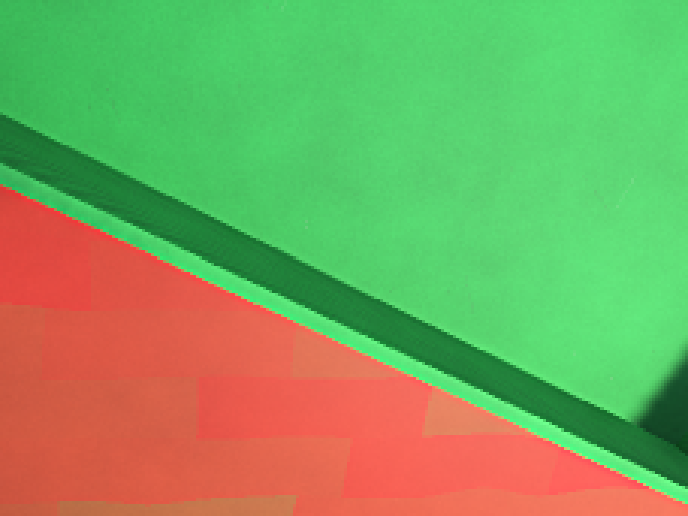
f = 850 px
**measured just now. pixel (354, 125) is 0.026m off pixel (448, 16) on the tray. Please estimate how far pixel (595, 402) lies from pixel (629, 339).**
0.017m

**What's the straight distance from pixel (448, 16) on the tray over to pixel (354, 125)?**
0.026m

